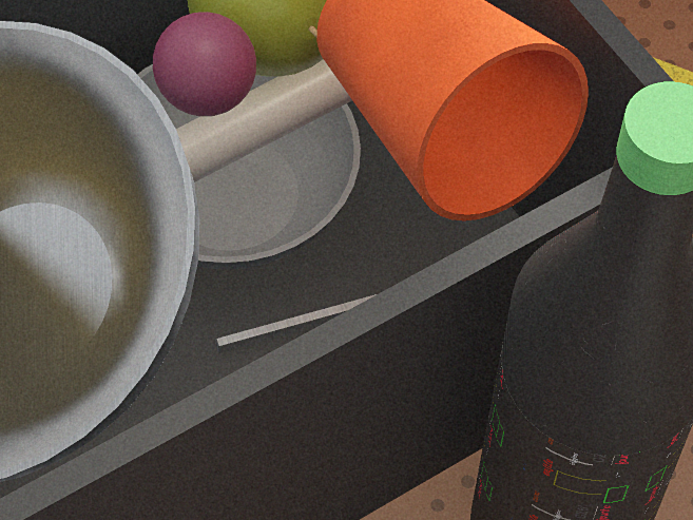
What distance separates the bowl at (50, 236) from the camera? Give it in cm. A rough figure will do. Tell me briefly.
The depth is 79cm.

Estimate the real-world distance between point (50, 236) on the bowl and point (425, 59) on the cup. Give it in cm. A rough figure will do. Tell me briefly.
The distance is about 18cm.

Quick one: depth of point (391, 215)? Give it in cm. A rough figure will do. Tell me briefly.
That's 90cm.

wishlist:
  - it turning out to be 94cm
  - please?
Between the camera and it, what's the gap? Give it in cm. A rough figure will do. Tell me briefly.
90cm from the camera.

